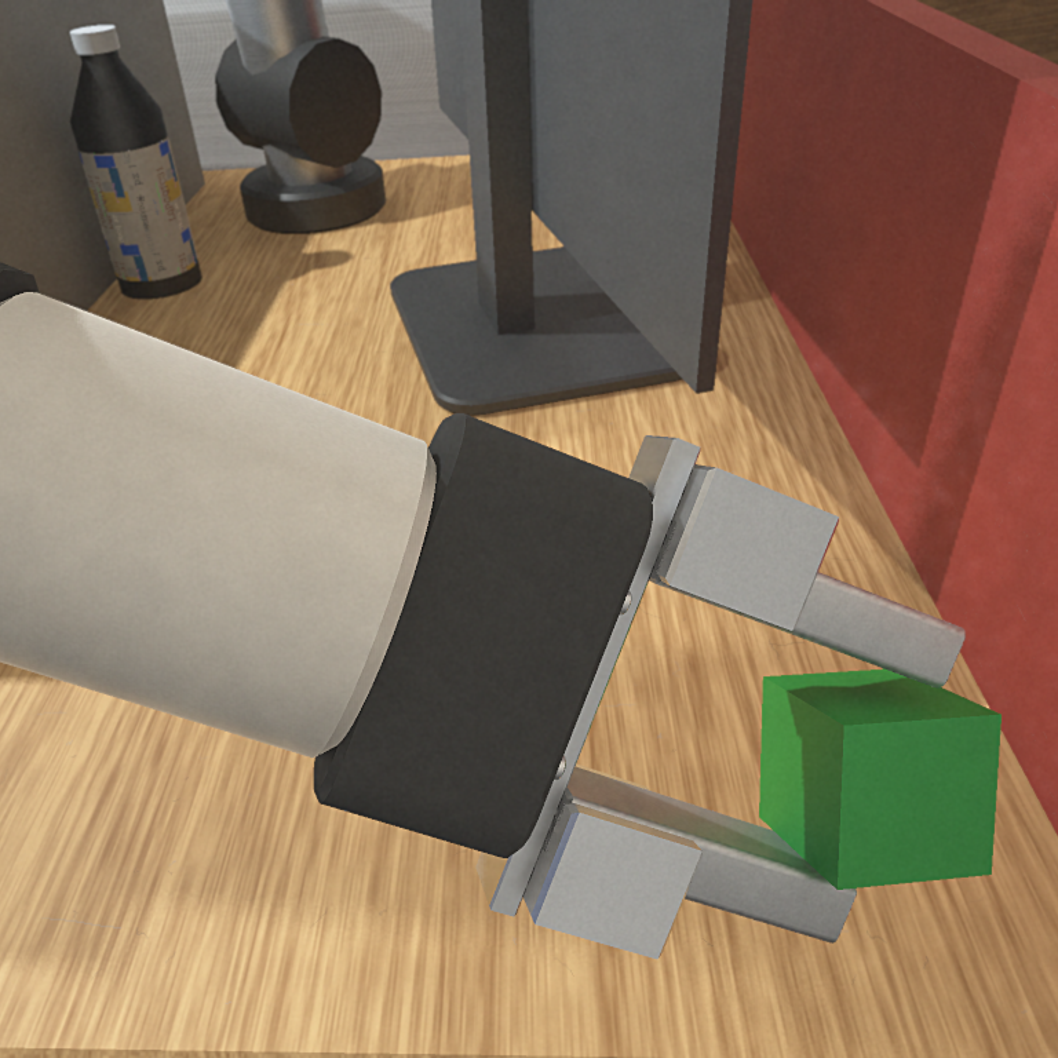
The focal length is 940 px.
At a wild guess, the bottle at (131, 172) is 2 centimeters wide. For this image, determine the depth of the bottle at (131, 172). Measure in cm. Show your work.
Real size: about 6.3 cm
Edge pixels: (85, 174), (169, 148)
Size in pixels = sqrt((169 - 85)^2 + (174 - 148)^2) = 88 px
Depth = focal length * real size / size in pixels = 940 * 6.3 / 88 = 67.3 cm
